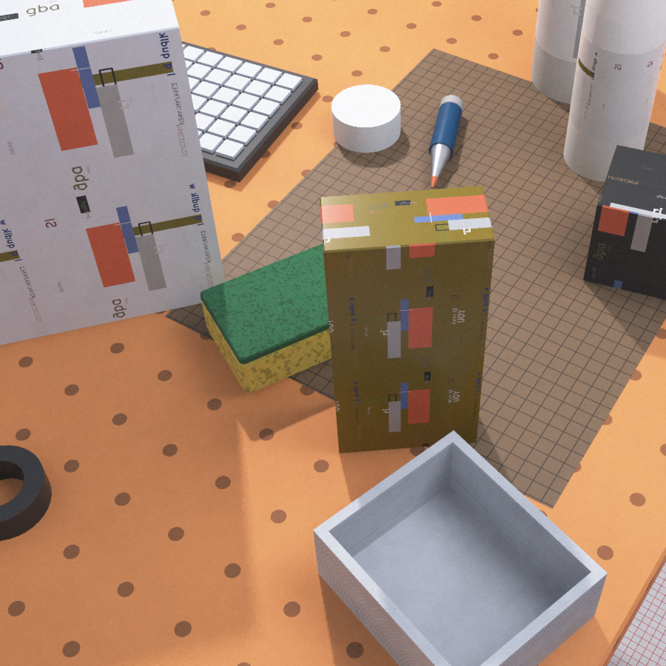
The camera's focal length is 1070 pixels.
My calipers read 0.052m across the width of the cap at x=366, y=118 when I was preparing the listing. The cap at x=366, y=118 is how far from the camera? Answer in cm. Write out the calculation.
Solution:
Actual size ≈ 5.2 cm (from the question)
Endpoints: (332, 118), (399, 118)
Apparent size = 399 - 332 = 67 px
Depth = focal length * actual size / apparent size = 1070 * 5.2 / 67 = 83.0 cm
